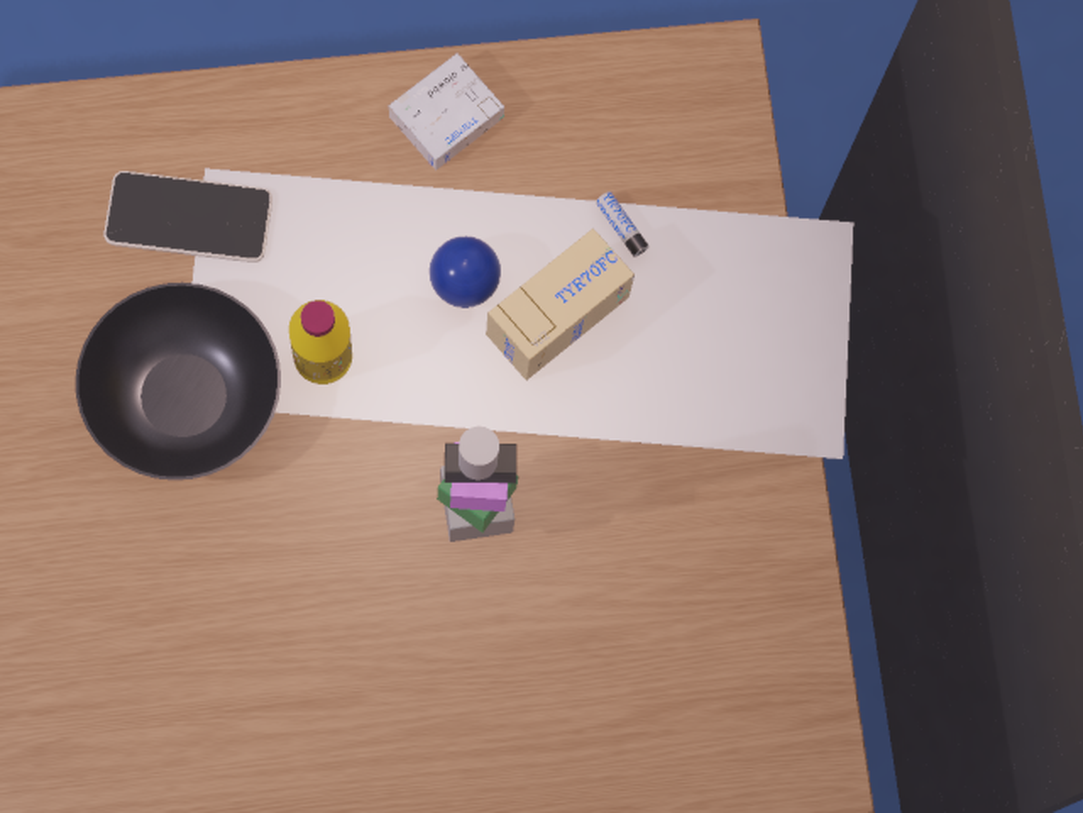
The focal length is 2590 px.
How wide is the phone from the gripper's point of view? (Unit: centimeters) 7
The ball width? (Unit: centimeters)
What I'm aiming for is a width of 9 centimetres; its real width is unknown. 6
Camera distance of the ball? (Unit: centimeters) 238
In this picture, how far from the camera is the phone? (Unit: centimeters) 244
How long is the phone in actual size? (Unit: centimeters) 15
